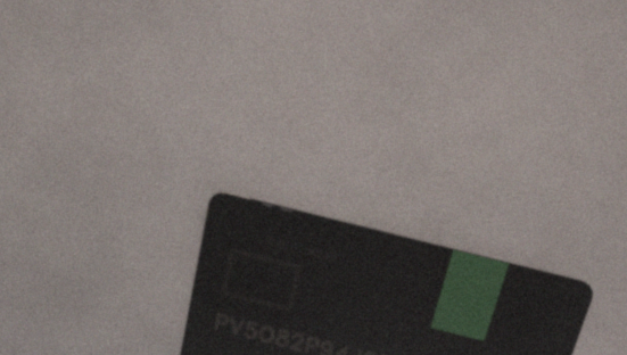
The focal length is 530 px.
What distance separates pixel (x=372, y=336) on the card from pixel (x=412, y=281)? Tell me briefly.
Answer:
Roughly 1.6 centimetres in a straight line.
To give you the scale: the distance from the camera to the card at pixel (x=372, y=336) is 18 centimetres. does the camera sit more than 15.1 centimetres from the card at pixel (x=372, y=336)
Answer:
yes
